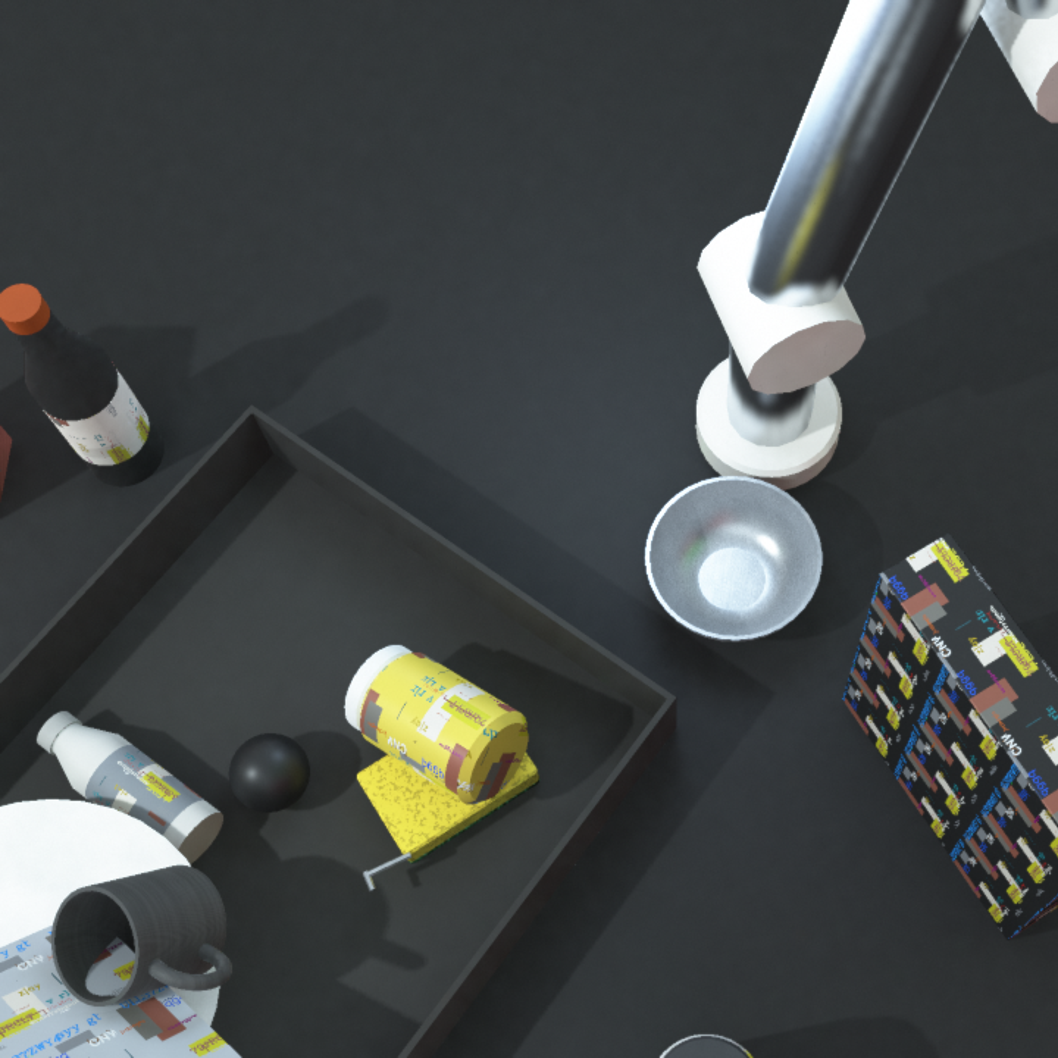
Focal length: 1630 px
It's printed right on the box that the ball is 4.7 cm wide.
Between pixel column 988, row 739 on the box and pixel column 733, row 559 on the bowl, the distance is 30.1 cm.
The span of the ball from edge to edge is 4.7 cm.
